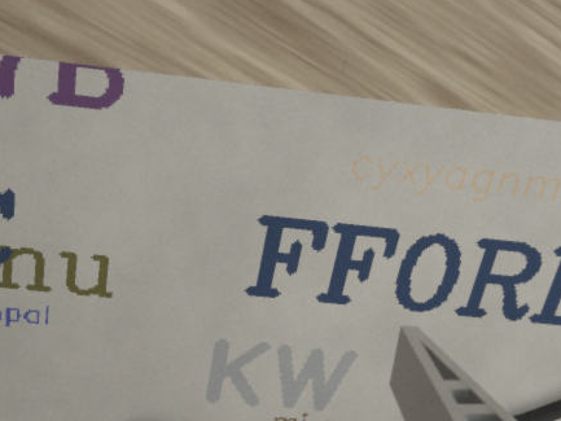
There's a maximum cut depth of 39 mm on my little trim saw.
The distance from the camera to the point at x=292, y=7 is 180 mm.
